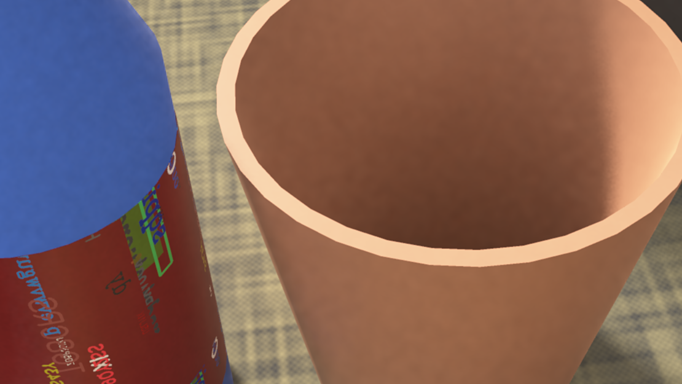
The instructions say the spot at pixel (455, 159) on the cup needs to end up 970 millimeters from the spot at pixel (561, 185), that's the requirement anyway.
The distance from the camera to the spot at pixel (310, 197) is 204 millimeters.
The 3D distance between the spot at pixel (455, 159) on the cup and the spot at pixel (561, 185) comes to 25 millimeters.
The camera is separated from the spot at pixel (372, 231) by 226 millimeters.
